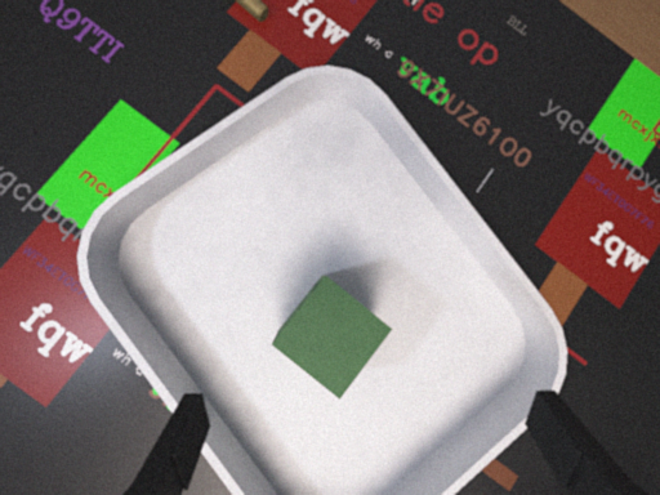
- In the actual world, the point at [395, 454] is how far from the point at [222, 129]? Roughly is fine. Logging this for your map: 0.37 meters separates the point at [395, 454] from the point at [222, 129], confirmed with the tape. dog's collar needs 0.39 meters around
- Based on your figure, 0.37 meters.
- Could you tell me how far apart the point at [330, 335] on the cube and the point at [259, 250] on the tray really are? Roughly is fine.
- I get 0.13 meters.
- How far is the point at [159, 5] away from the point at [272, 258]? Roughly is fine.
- Straight line: 0.31 meters.
